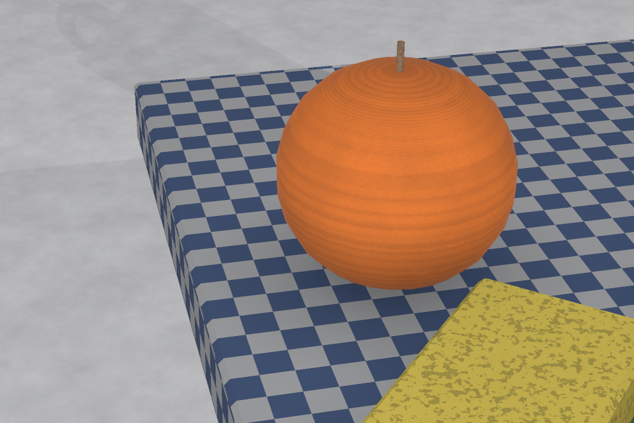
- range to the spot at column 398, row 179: 446 mm
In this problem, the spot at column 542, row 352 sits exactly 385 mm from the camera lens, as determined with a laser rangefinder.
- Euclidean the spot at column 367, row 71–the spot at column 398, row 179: 42 mm
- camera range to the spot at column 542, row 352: 385 mm
